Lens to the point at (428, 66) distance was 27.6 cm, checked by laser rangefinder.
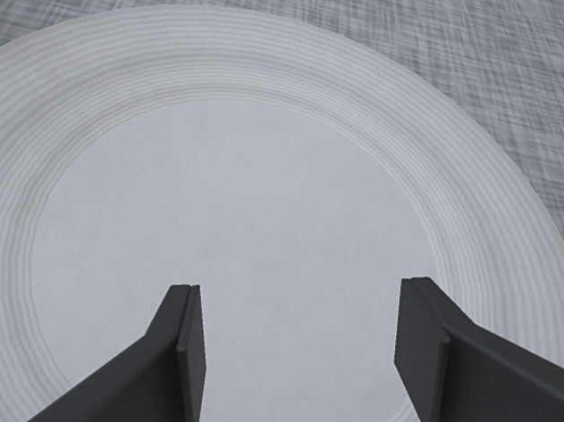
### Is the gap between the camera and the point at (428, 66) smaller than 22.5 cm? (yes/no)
no

